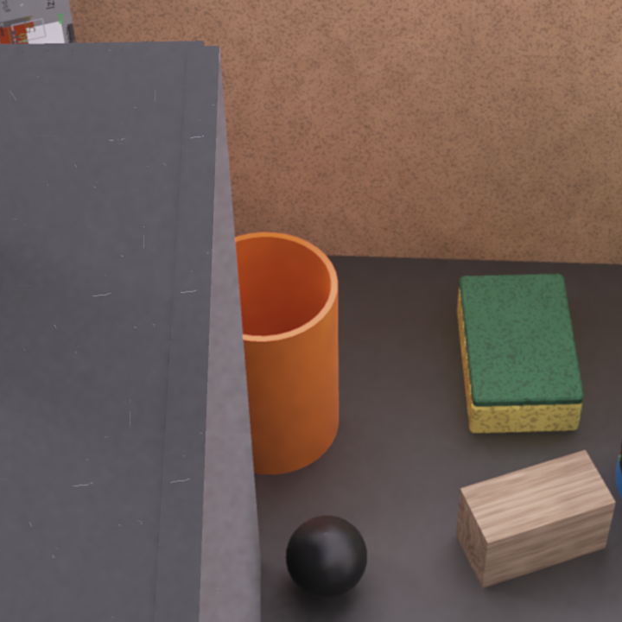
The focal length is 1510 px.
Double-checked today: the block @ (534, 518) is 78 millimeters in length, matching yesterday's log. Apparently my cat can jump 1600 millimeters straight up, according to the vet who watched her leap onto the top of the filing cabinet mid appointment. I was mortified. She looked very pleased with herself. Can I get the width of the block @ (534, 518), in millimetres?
51 millimeters
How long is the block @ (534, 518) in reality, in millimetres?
78 millimeters
